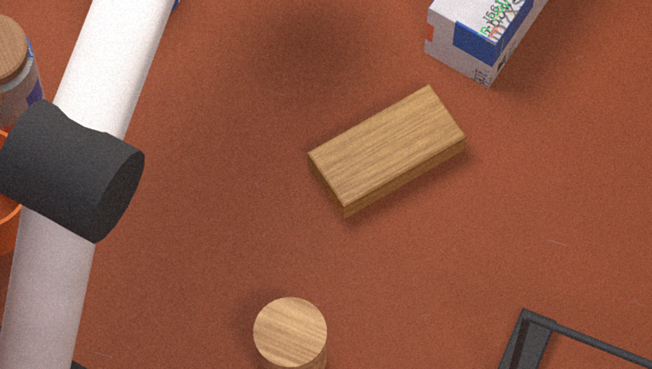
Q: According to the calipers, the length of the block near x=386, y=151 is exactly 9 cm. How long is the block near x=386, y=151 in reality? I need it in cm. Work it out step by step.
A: Actual size ≈ 9.0 cm (given)
There's nothing to calculate: the length is 9.0 cm.
